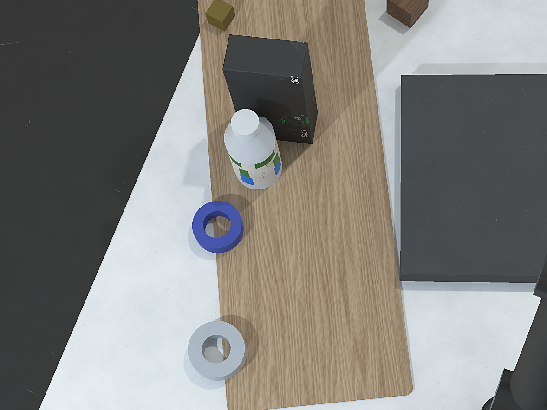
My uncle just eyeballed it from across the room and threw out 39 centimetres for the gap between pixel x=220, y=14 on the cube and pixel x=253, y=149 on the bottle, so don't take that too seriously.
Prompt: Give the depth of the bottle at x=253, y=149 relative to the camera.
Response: ~126 centimetres

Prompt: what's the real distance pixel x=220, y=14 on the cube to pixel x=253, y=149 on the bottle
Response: ~23 centimetres

